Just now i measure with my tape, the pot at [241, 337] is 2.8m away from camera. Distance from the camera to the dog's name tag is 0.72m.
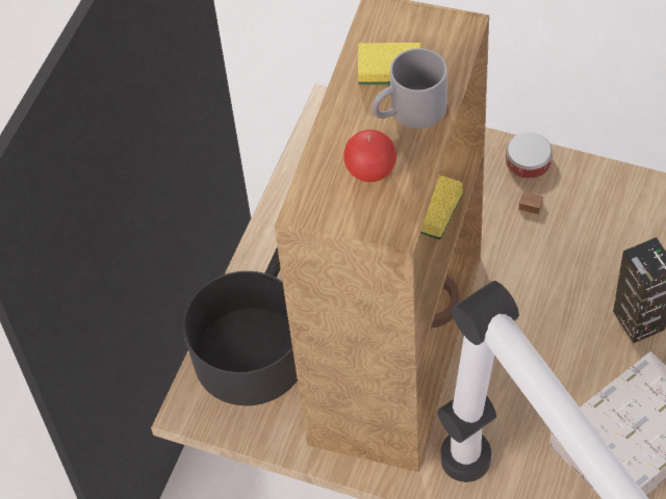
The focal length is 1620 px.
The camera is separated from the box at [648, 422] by 2.6m.
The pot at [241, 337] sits 2.8m from the camera.
